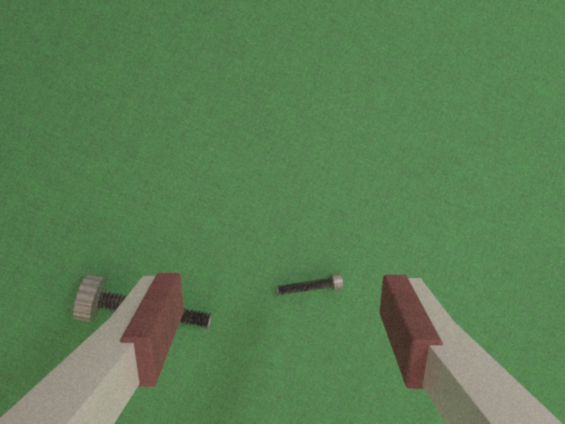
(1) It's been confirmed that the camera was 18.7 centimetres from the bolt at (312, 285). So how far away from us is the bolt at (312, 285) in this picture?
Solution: Seen from the camera, the bolt at (312, 285) lies at a depth of 18.7 centimetres.
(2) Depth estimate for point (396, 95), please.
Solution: The z-distance from the camera to point (396, 95) is 20.7 centimetres.
